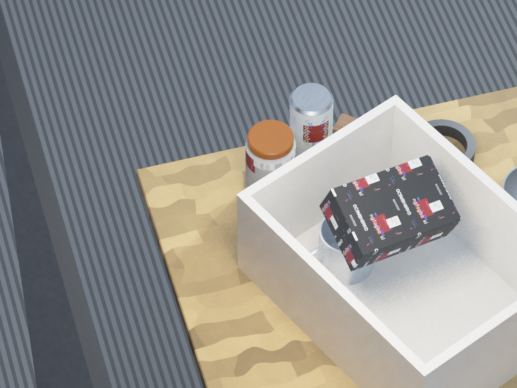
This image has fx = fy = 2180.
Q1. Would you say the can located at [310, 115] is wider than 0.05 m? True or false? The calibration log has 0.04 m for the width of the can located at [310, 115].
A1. false

